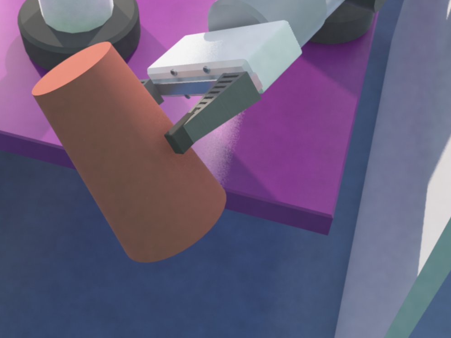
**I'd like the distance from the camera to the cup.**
34 cm

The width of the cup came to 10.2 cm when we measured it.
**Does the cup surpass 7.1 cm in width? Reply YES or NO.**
YES

